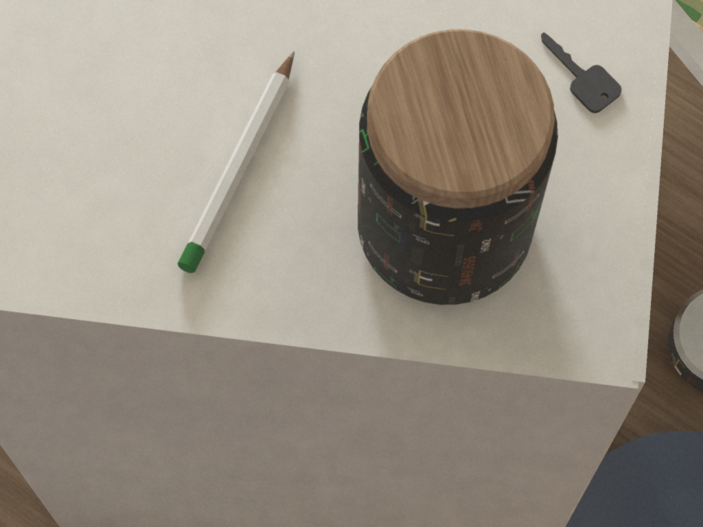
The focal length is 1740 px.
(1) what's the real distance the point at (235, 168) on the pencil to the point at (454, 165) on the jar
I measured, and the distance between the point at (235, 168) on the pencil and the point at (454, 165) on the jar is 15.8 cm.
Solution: It's 15.8 cm, as stated.
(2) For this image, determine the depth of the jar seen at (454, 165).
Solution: The camera is 69 cm from the jar seen at (454, 165).
